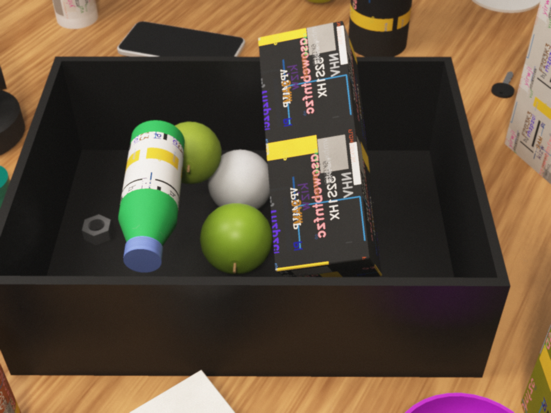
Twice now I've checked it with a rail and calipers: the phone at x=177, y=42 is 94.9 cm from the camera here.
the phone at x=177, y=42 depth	94.9 cm
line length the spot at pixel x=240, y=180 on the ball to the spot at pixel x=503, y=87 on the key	35.2 cm
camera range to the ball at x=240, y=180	70.8 cm
